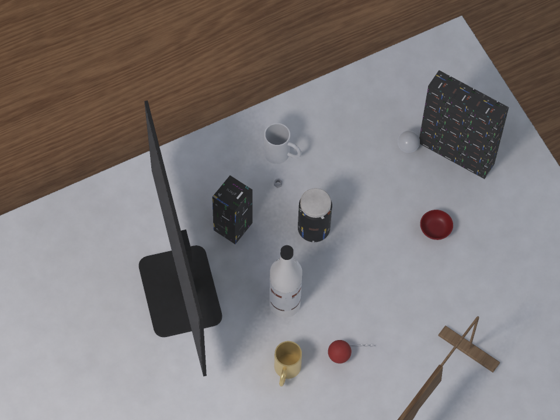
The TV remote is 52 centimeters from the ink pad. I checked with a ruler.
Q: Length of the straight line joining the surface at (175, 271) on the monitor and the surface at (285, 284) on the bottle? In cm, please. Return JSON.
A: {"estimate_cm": 34}
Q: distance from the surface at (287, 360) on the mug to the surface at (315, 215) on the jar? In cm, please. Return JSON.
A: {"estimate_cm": 36}
